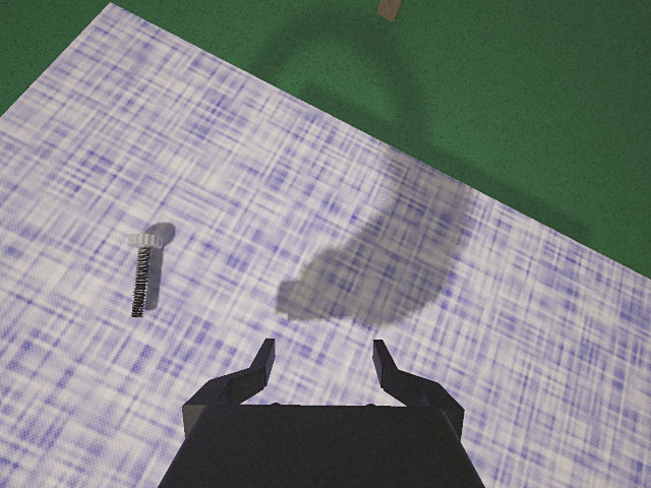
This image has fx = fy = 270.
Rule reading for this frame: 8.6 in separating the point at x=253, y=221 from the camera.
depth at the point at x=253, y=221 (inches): 8.6
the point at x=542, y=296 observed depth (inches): 9.5
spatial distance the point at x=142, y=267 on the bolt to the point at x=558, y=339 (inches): 13.5
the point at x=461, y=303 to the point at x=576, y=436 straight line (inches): 5.5
